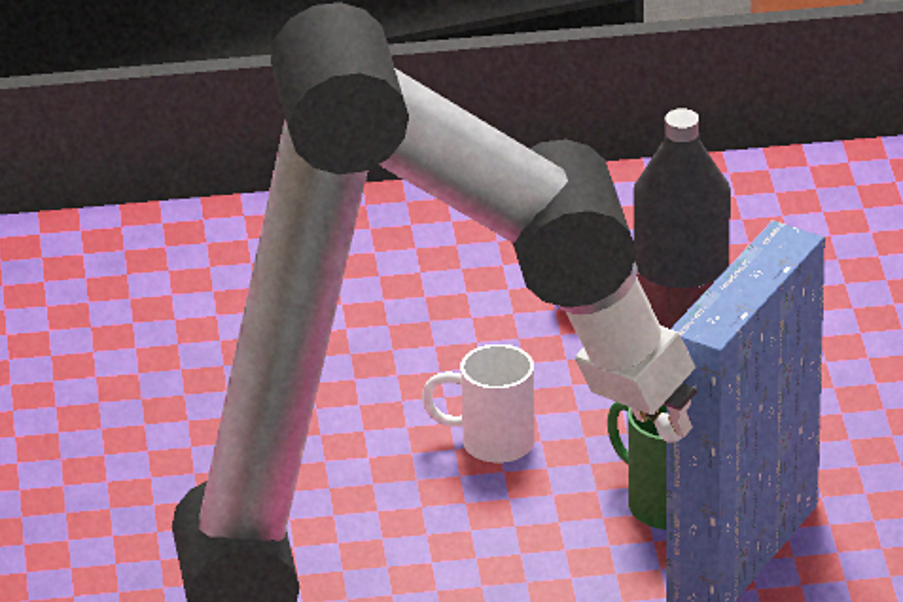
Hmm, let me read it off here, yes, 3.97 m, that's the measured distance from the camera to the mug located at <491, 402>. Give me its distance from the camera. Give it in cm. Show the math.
Distance from the camera = 397.0 cm (from the question)
So the depth is 397.0 cm.
